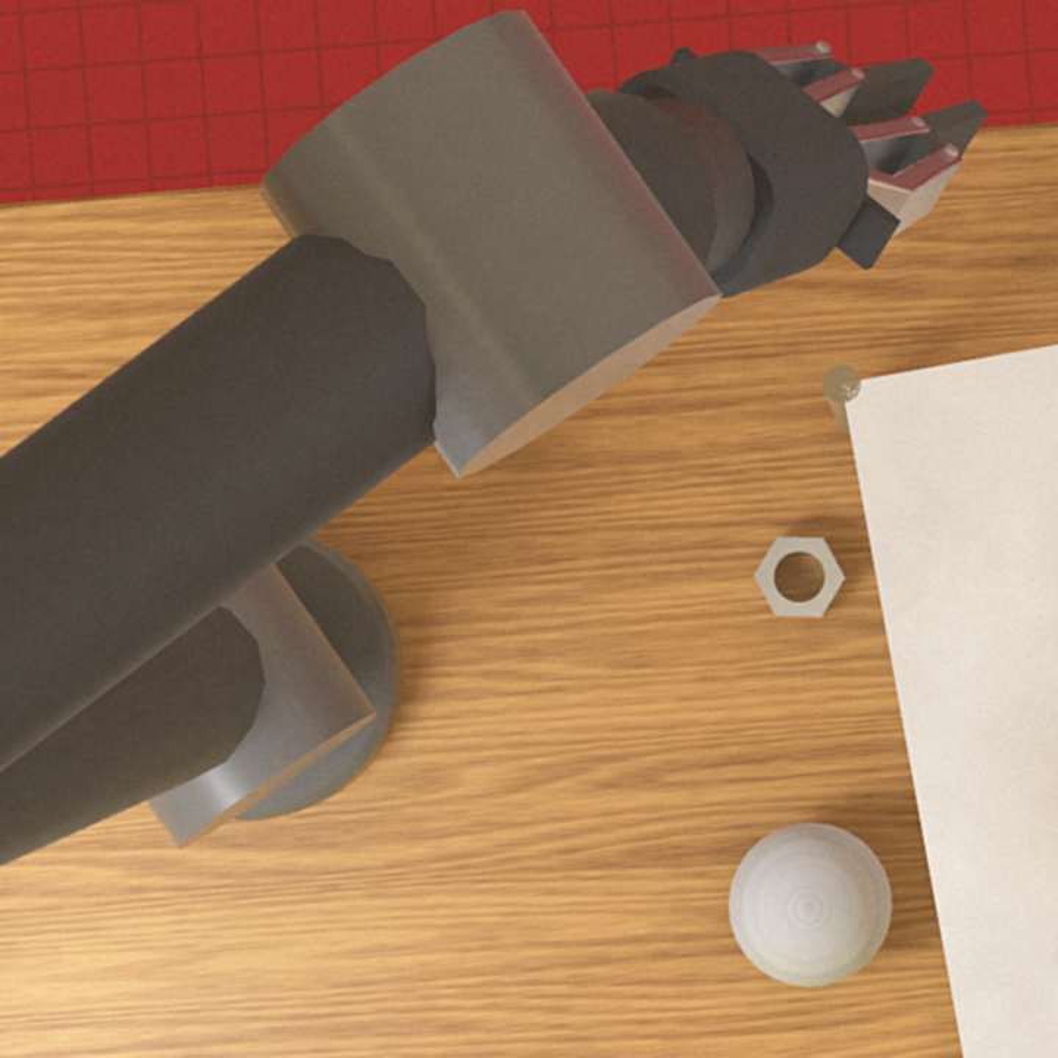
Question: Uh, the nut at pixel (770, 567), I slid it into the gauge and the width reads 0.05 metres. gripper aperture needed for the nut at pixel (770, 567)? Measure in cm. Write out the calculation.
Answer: Real span ≈ 5.0 cm (given)
No estimate is needed, so the answer is 5.0 cm.
